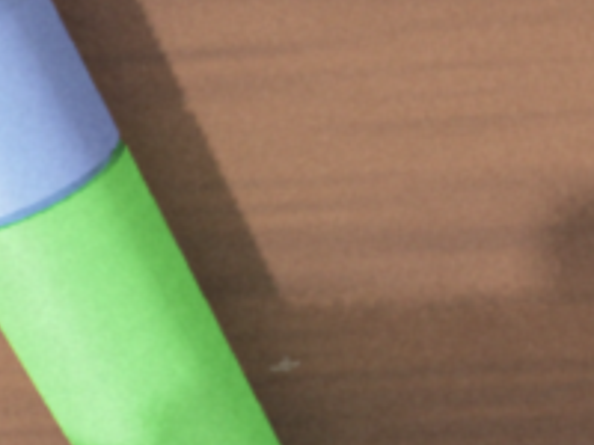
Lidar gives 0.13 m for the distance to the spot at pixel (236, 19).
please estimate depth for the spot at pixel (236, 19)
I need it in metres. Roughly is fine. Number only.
0.13
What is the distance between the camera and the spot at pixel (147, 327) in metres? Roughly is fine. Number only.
0.13
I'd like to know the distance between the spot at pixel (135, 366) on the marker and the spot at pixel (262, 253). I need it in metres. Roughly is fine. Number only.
0.02
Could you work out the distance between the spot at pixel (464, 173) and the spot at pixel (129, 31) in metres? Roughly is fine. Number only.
0.04
